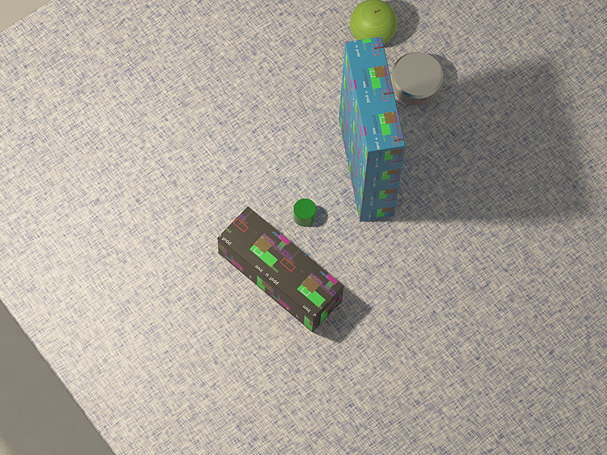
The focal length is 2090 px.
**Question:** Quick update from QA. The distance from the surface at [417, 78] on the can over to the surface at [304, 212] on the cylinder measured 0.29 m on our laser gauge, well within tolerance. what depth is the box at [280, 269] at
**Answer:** The camera is 3.15 m from the box at [280, 269].

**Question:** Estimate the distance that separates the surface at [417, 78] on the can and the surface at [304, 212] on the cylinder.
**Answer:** Using the given value, 0.29 m.

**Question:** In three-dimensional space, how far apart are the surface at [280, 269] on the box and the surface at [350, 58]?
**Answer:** Straight line: 0.34 m.

